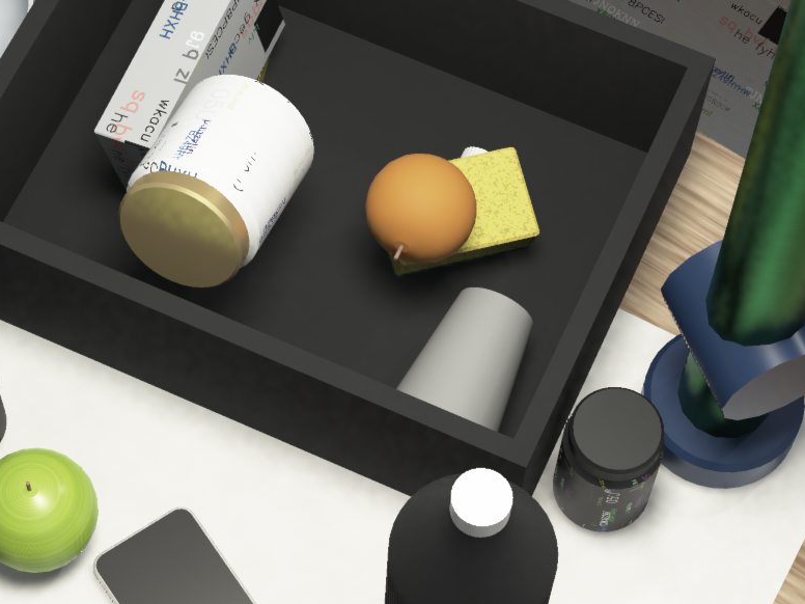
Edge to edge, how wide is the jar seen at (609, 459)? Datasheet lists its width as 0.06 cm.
Roughly 0.06 metres. The 0.06 cm figure must have the wrong number or unit.

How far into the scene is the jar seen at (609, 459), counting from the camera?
approximately 1.44 metres

